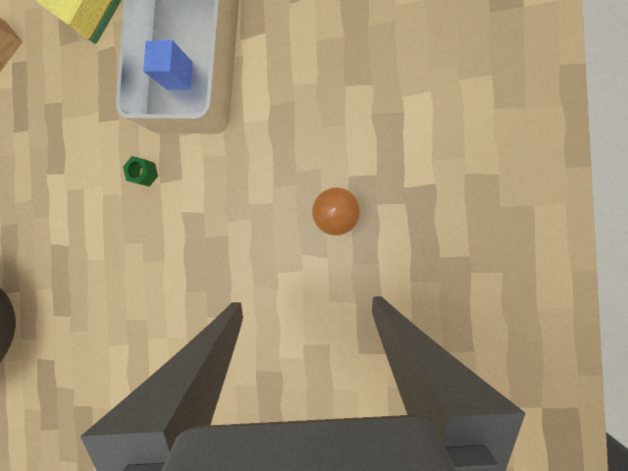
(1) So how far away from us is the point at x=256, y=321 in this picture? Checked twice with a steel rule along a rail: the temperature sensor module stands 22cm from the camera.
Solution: The depth of the point at x=256, y=321 is 23cm.
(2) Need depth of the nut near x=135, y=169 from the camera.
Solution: The depth of the nut near x=135, y=169 is 24.6cm.
